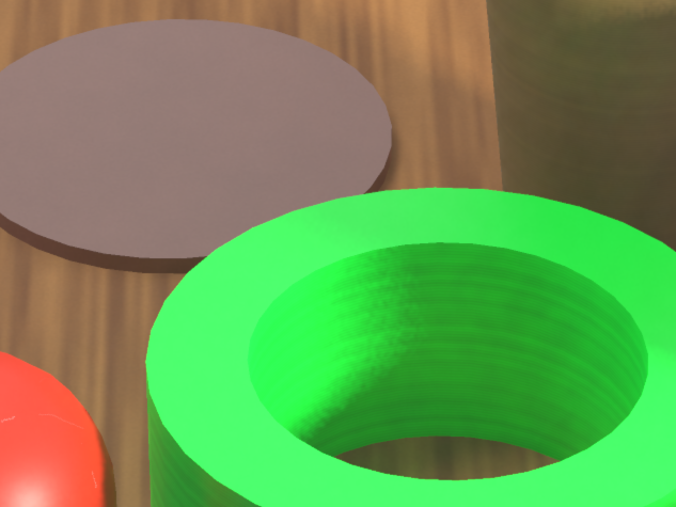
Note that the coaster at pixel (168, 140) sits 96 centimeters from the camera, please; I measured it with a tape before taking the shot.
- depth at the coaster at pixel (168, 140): 96 centimeters
